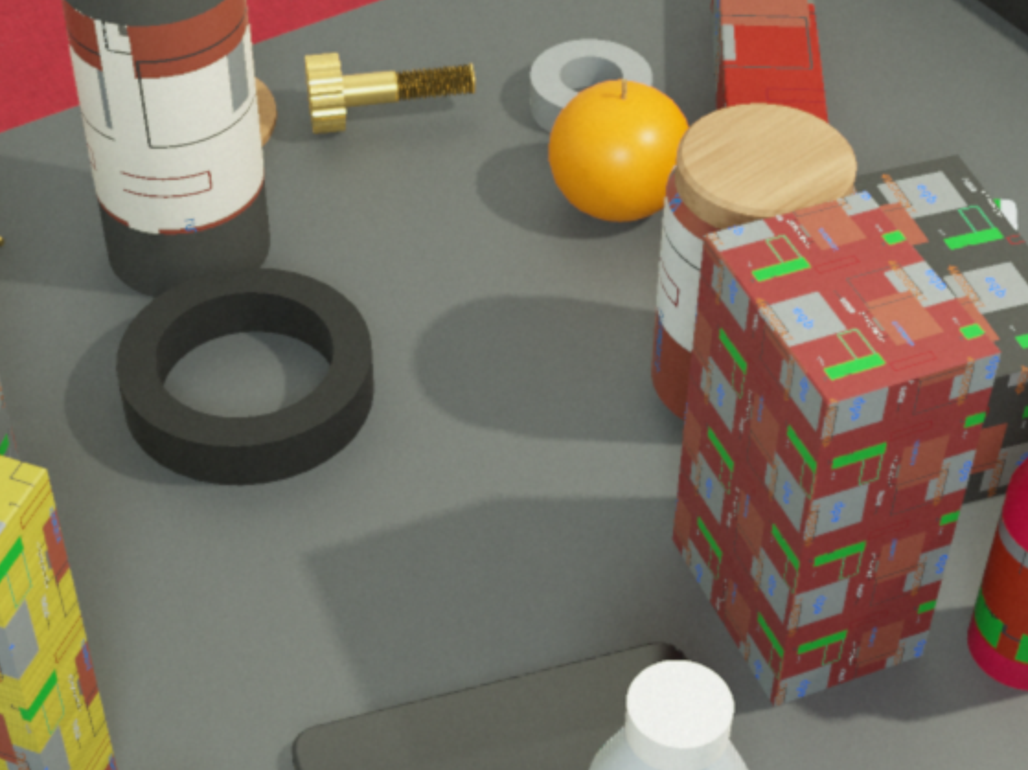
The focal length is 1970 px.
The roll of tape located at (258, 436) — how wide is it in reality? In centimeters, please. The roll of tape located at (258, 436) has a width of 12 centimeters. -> 12 cm
